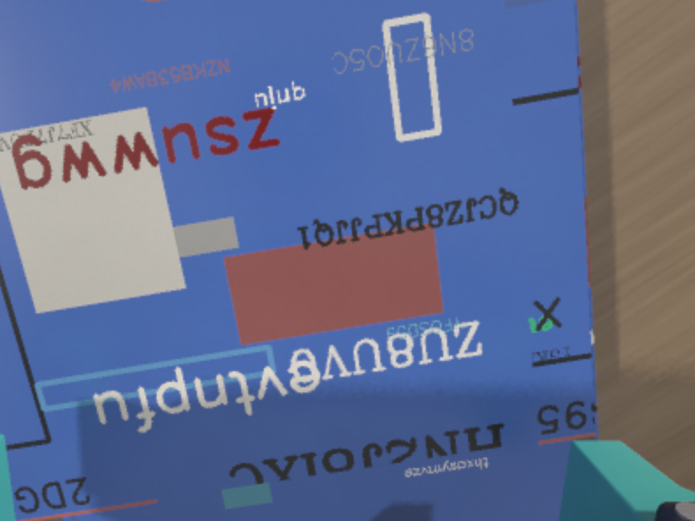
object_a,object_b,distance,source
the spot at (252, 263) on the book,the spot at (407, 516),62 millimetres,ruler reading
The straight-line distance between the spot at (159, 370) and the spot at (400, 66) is 71 millimetres.
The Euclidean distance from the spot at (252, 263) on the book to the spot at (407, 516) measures 62 millimetres.
